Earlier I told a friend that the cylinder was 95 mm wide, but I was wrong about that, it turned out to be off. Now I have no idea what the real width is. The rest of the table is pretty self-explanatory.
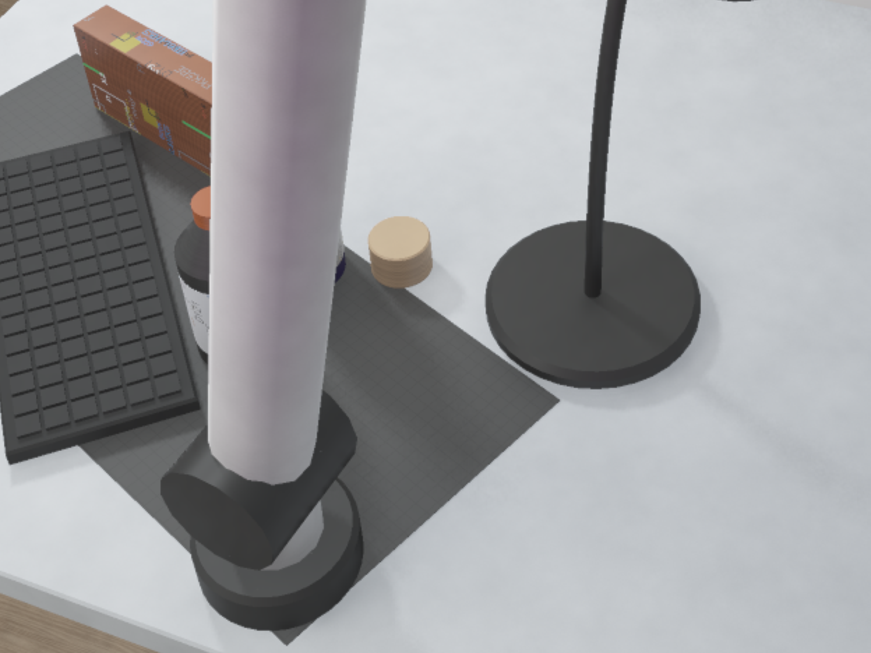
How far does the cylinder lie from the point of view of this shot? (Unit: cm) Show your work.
Physical size ≈ 4.4 cm
Edge pixels: (371, 255), (430, 248)
Size in pixels = √((430 - 371)² + (255 - 248)²) = 59 px
Focal length ≈ 1470 px
Depth = focal length × physical size / size in pixels = 1470 × 4.4 / 59 = 109.6 cm
